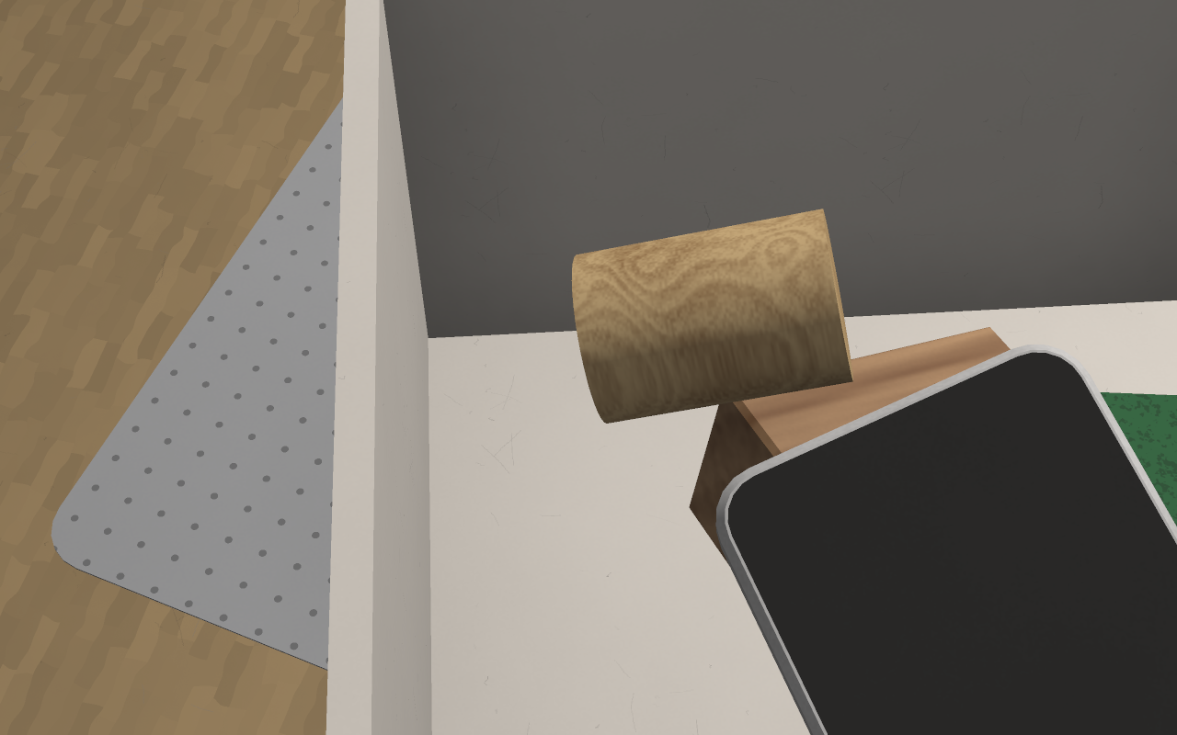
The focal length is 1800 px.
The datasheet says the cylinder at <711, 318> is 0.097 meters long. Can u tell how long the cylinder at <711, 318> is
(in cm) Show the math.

Real size ~ 9.7 cm (from the question)
No estimate is needed, so the answer is 9.7 cm.
